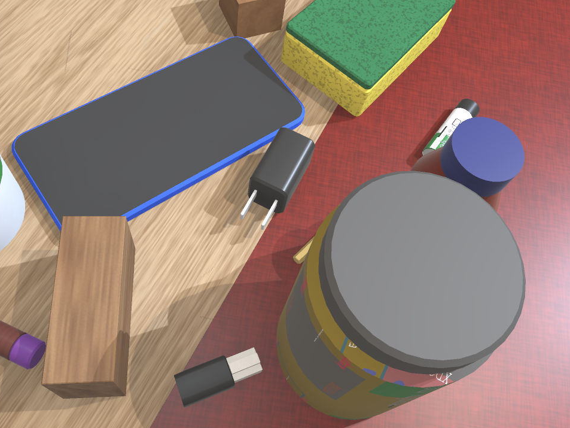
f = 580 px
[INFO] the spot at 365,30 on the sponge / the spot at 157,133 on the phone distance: 142 mm
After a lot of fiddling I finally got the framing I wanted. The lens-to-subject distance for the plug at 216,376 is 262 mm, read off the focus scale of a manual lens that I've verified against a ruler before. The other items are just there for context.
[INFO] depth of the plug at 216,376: 262 mm
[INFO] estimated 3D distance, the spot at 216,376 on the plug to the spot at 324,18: 206 mm
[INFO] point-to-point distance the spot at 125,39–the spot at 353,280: 246 mm
